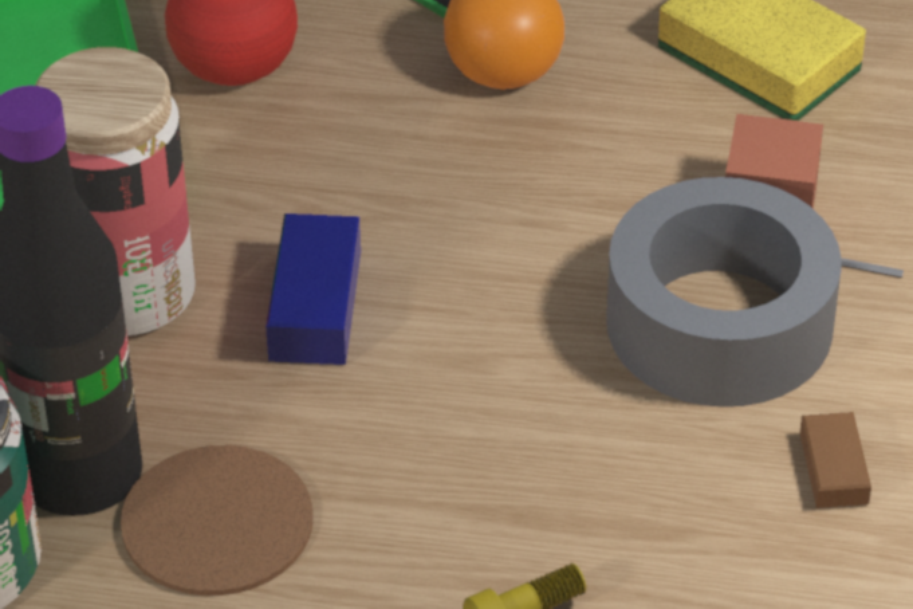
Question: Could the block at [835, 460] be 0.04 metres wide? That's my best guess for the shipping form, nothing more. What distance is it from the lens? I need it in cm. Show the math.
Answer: True span: about 2.8 cm
Opposite edges: (808, 465), (863, 453)
Apparent span = sqrt((863 - 808)^2 + (465 - 453)^2) = 56 px
Focal length: about 2890 px
Distance = focal length * true span / apparent span = 2890 * 2.8 / 56 = 144.5 cm
